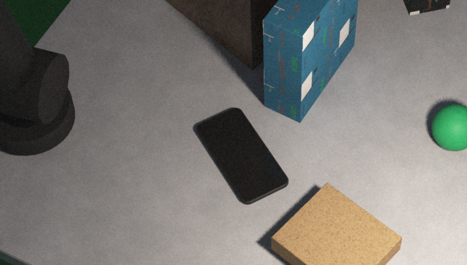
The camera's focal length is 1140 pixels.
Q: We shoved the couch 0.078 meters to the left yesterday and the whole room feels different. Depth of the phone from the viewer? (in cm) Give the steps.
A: Real span ≈ 7.5 cm
Edges: (221, 169), (263, 141)
Span in the image = √((263 - 221)² + (169 - 141)²) = 50 px
Distance = focal length × real span / span in the image = 1140 × 7.5 / 50 = 171.0 cm
